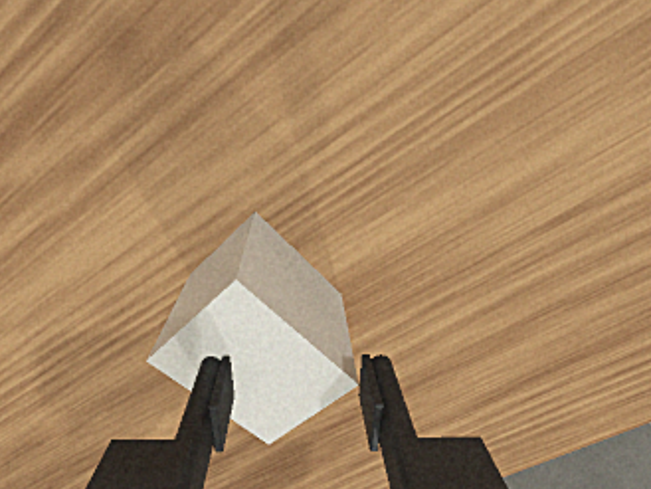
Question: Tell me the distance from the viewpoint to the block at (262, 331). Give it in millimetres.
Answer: 99

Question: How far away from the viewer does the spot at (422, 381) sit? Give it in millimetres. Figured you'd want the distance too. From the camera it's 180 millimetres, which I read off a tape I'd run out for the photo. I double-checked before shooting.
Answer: 180

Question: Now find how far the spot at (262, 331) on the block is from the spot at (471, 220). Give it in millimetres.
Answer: 90

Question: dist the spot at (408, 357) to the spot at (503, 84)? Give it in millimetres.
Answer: 109

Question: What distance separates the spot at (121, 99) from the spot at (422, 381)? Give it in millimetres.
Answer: 163

